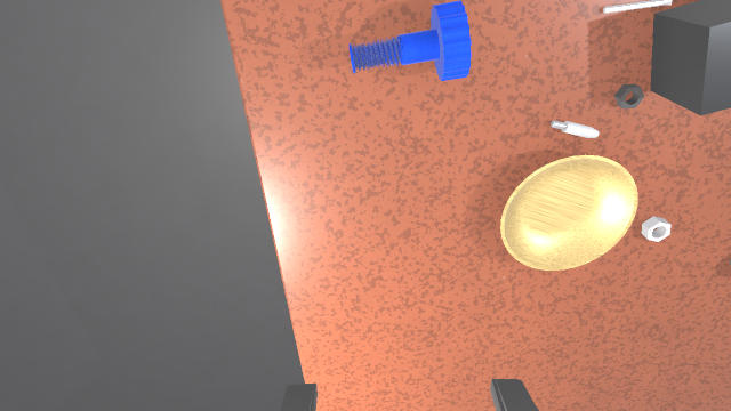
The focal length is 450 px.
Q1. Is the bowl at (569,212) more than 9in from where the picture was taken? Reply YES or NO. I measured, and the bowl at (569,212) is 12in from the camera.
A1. YES

